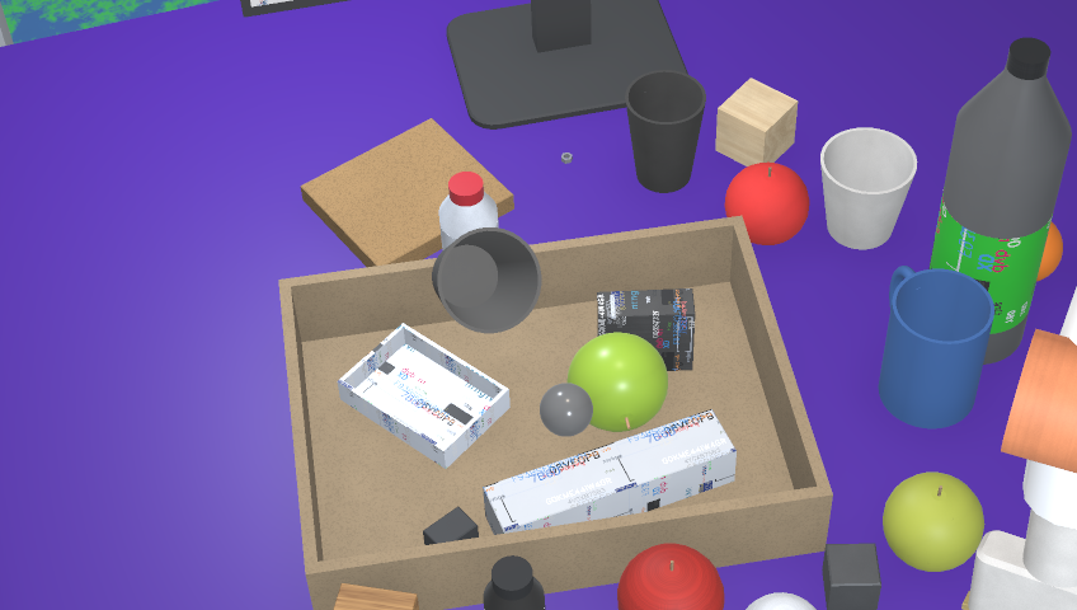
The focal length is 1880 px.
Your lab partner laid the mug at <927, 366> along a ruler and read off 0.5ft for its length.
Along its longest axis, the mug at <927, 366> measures 0.5ft.
